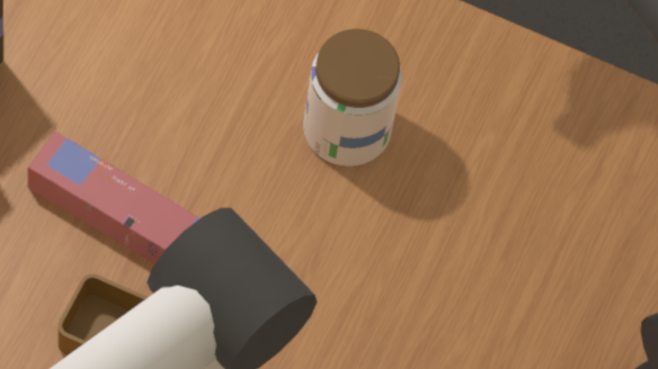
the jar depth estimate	10.6 ft
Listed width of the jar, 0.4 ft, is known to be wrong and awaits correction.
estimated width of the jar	0.3 ft
